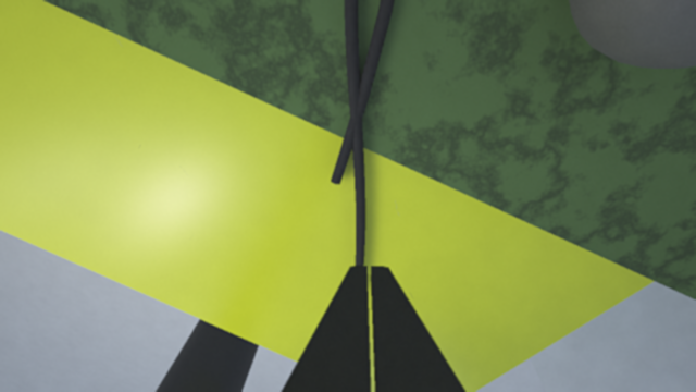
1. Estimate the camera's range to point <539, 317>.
Relative to the camera, point <539, 317> sits at a depth of 0.223 metres.
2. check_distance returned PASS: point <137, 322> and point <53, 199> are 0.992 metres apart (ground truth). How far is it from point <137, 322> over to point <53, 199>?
From point <137, 322> to point <53, 199> it is 0.992 metres.
